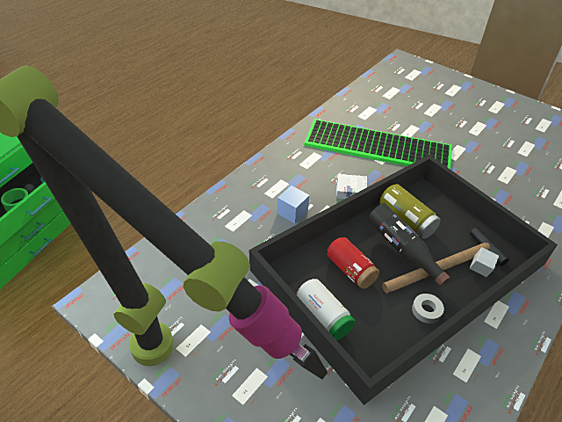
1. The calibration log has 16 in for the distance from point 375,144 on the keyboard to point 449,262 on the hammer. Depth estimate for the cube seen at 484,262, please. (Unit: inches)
About 39 in.
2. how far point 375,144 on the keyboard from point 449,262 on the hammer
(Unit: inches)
16 in.
